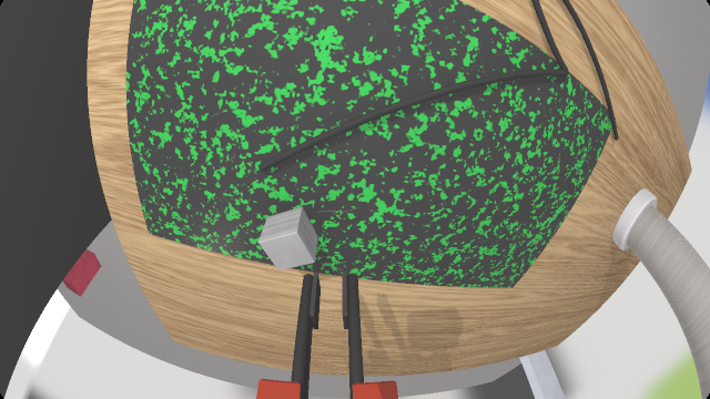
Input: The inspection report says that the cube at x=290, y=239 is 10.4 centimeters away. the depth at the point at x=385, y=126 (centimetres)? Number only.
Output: 10
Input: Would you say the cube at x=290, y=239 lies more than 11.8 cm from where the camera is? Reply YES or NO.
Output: NO
